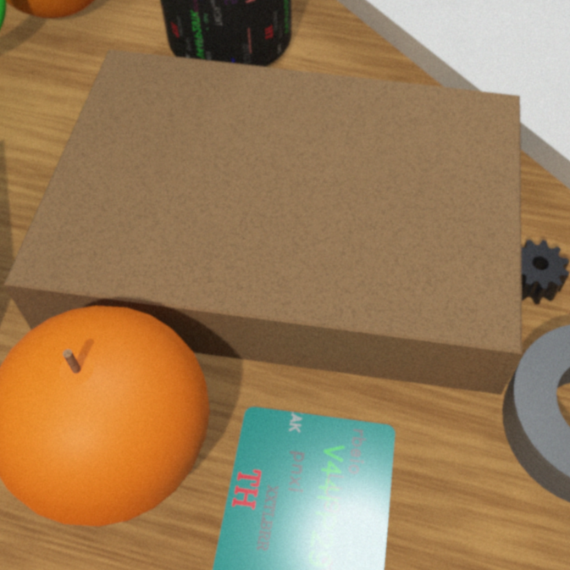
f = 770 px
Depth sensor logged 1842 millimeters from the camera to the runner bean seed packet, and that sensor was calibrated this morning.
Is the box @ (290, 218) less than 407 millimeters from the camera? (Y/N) Y
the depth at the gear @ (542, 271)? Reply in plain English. The distance between the lens and the gear @ (542, 271) is 292 millimeters.
